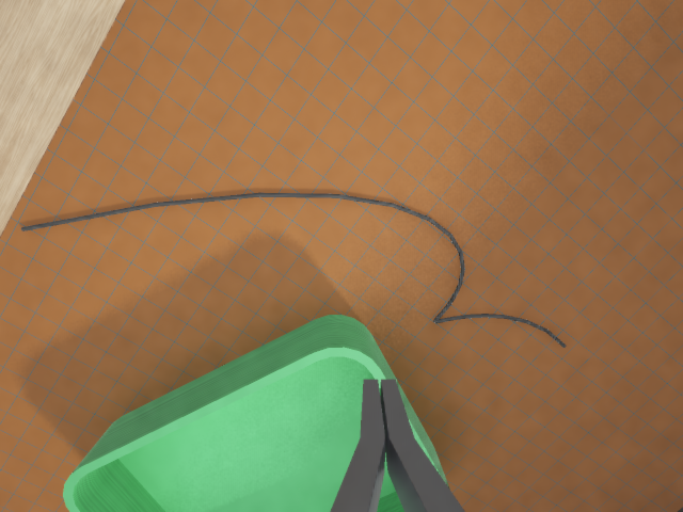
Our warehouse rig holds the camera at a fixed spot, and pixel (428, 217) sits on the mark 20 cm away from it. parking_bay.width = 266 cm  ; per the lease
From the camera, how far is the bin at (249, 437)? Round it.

23 cm

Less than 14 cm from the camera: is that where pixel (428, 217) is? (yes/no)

No

